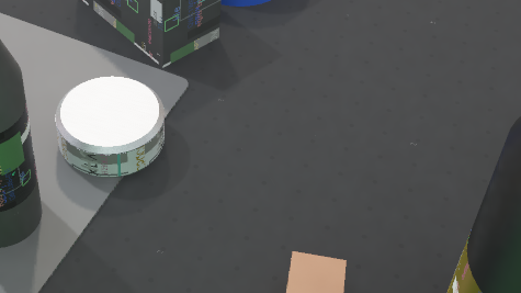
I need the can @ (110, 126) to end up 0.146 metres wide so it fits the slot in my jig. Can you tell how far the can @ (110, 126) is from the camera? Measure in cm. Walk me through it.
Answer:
True size: about 8.2 cm
Endpoints: (56, 127), (163, 127)
Apparent size = 163 - 56 = 107 px
Focal length: about 890 px
Depth = focal length * true size / apparent size = 890 * 8.2 / 107 = 68.2 cm
